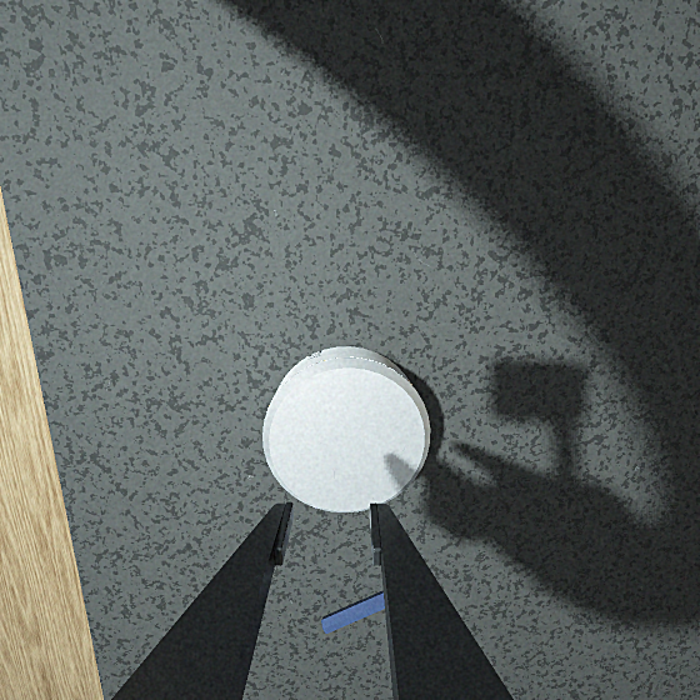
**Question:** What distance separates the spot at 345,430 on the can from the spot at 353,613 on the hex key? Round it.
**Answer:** 15 centimetres

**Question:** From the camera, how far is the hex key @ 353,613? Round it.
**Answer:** 22 centimetres

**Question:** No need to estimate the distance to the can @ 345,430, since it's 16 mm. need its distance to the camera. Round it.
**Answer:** I think there's been a mix-up: it looks like 16 centimetres, not 16 mm.

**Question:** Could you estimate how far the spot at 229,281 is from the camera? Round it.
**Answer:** 18 centimetres

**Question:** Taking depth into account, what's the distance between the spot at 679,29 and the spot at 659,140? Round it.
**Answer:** 5 centimetres

